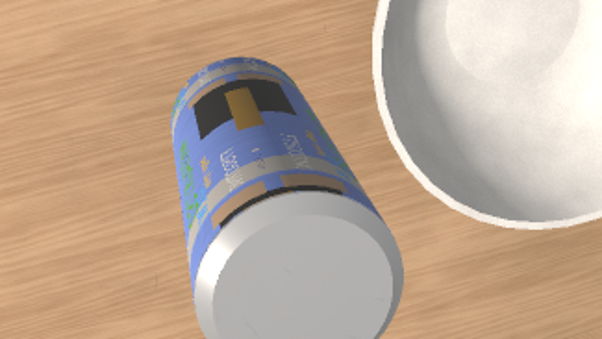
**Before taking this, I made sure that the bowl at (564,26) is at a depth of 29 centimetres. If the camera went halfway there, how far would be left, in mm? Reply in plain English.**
Going by the figure you gave, it's 145 millimeters.

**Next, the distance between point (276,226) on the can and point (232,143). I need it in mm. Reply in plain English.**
Straight line: 41 millimeters.

